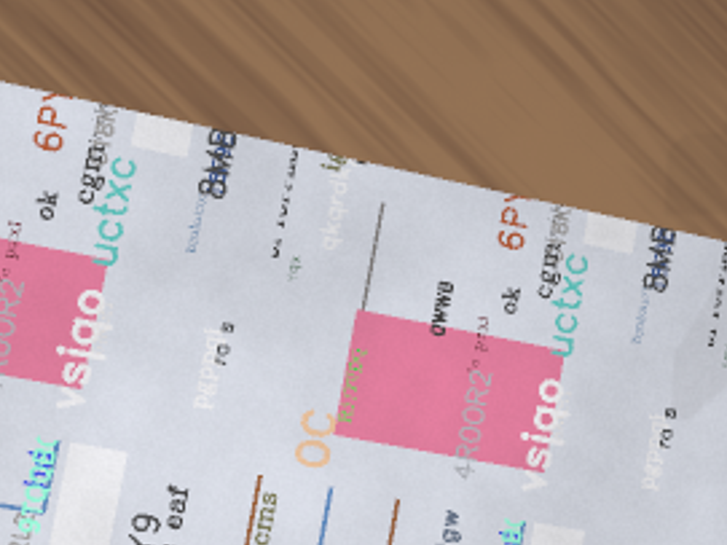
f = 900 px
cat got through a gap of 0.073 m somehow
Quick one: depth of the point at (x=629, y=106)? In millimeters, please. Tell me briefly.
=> About 223 millimetres from the camera.
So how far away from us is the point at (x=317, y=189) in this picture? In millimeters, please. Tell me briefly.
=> 216 millimetres, roughly.
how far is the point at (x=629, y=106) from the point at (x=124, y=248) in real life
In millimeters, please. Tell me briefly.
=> That's roughly 125 millimetres.
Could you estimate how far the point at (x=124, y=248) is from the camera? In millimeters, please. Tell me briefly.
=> The depth is 211 millimetres.
